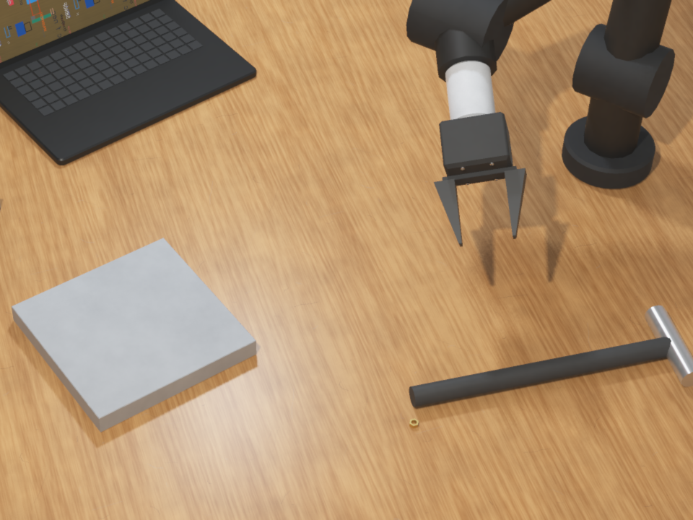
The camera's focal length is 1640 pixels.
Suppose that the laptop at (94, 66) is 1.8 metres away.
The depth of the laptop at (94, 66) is 1.8 metres.
